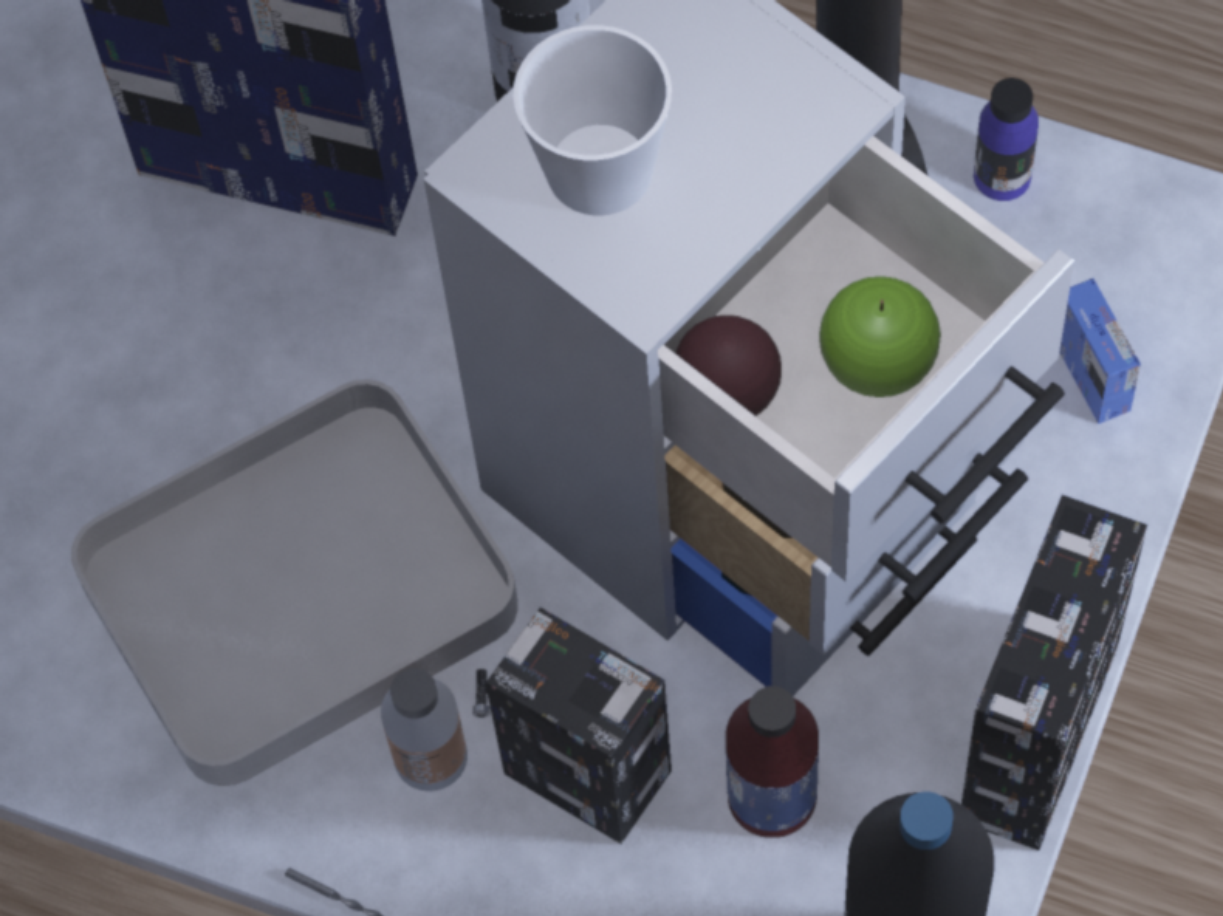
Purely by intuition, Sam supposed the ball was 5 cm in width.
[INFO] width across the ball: 6 cm.
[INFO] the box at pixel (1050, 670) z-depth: 207 cm.
